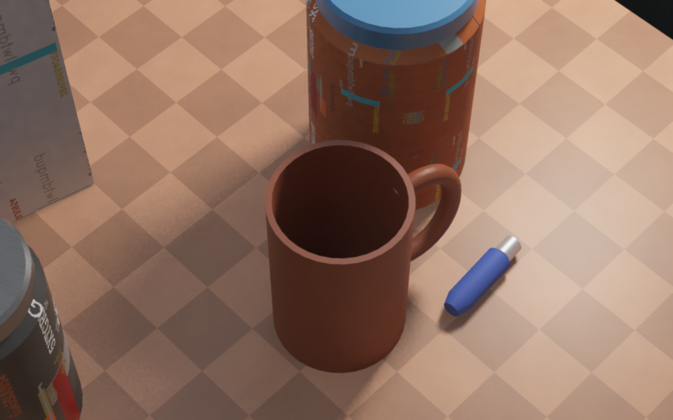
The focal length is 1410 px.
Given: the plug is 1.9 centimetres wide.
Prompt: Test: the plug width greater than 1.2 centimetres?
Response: Yes.

